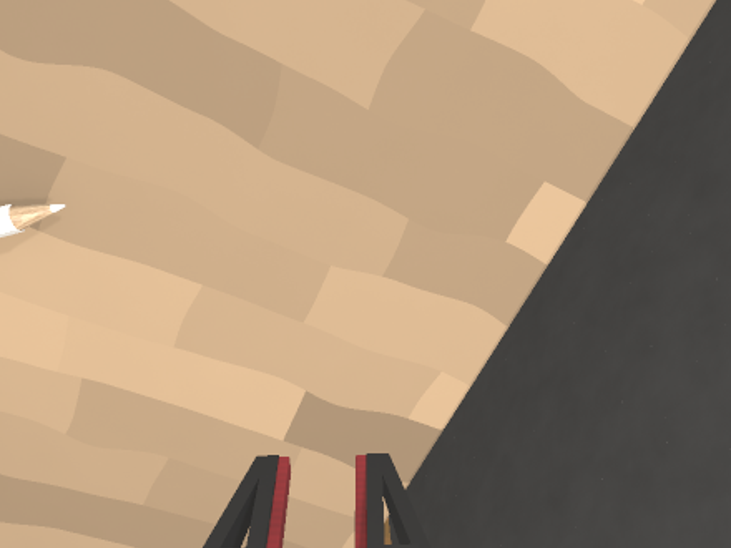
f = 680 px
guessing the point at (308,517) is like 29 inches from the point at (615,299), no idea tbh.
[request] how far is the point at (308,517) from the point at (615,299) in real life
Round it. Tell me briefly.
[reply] Between the point at (615,299) and the point at (308,517), the distance is 23 inches.
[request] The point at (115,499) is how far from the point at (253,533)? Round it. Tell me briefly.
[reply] The point at (253,533) and the point at (115,499) are 7 inches apart.
